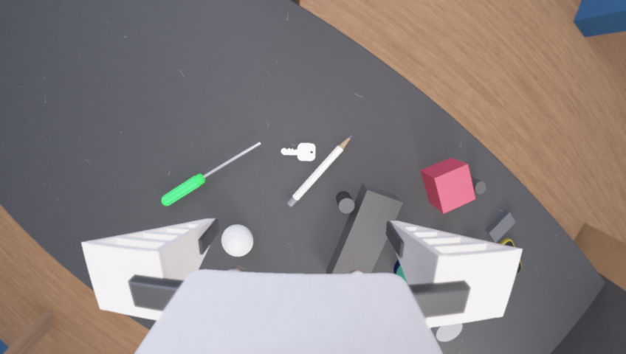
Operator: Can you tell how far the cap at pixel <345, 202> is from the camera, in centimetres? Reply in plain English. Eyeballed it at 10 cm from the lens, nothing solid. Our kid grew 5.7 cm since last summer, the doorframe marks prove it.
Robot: That's 35 cm.
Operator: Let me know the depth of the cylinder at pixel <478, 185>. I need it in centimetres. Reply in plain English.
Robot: 36 cm or so.
